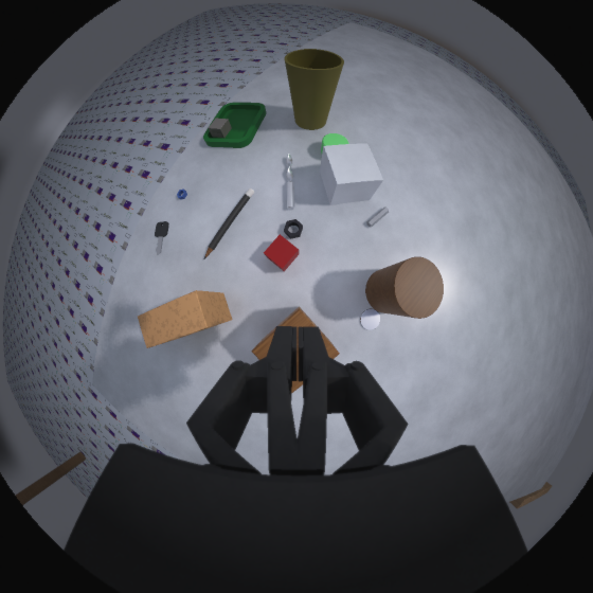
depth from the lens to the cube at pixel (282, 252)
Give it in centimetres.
21.5
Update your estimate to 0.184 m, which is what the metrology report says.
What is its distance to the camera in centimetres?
18.4
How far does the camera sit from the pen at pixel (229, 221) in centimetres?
20
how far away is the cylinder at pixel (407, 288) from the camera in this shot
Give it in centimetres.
13.7
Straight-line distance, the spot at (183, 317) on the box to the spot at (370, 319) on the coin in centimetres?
16.7
